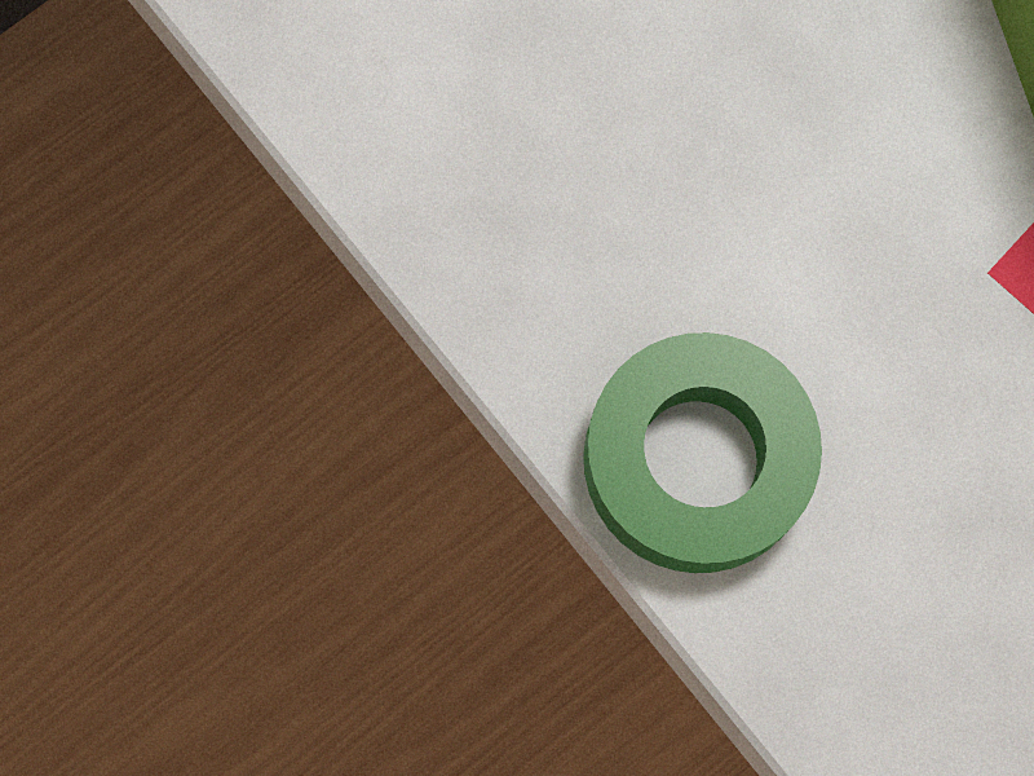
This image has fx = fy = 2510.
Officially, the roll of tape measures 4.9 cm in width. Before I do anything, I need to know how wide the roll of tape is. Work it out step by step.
Physical size ≈ 4.9 cm (given)
So the width is 4.9 cm.
